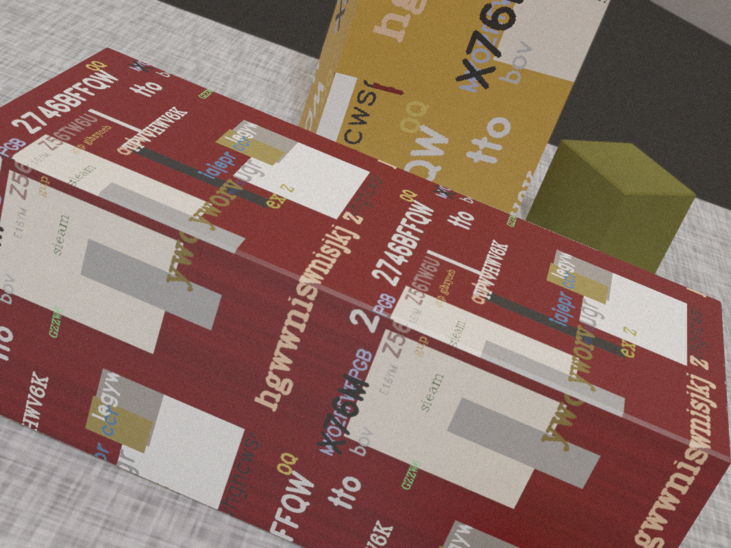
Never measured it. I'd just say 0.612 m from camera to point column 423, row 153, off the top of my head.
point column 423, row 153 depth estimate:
0.443 m
